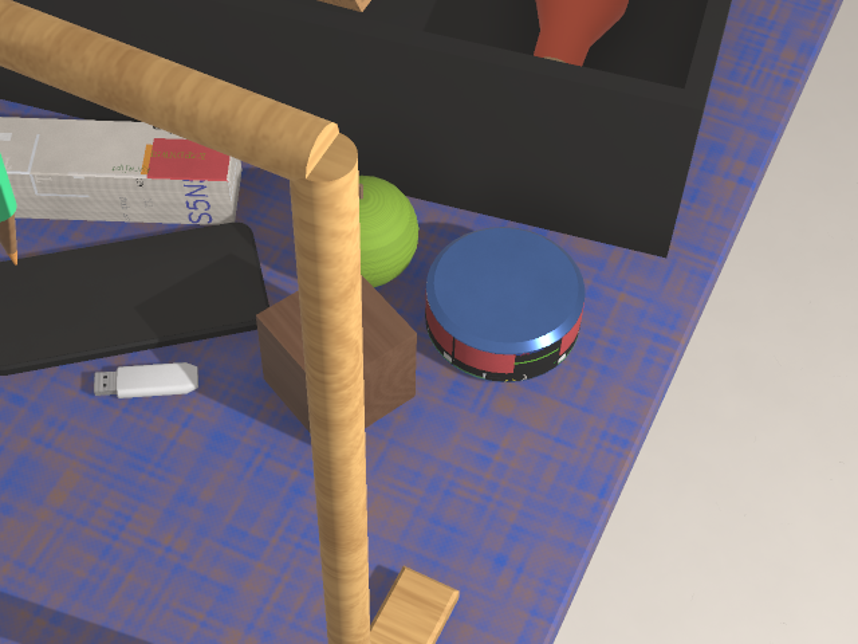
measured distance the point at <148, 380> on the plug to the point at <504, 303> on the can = 19.2 cm
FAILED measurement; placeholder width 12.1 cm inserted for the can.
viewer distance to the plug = 76.7 cm
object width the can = 8.4 cm
